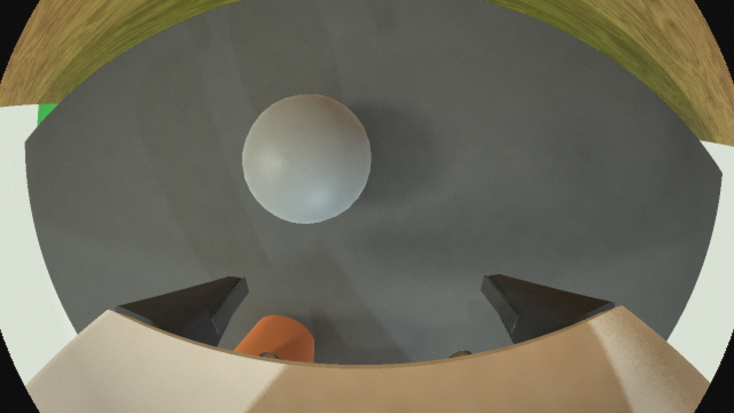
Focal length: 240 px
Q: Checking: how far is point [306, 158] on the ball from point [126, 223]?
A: 216 millimetres.
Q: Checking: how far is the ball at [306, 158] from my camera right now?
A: 75 millimetres.
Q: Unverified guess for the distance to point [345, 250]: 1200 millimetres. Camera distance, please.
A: 144 millimetres.
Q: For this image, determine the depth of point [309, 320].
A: 159 millimetres.
